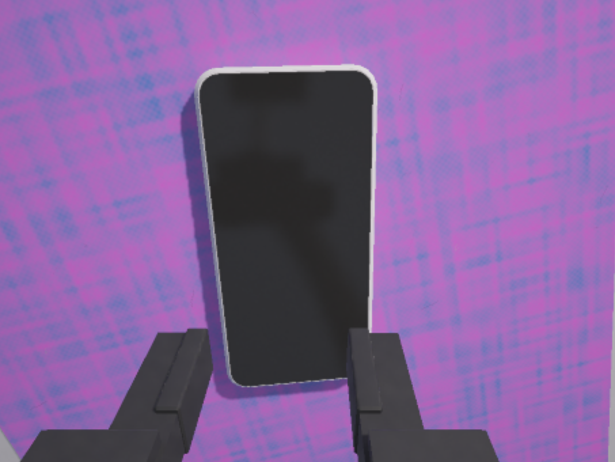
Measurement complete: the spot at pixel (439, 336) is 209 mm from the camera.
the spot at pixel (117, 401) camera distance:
206 mm
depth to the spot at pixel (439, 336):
209 mm
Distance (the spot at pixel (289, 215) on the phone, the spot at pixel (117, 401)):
127 mm
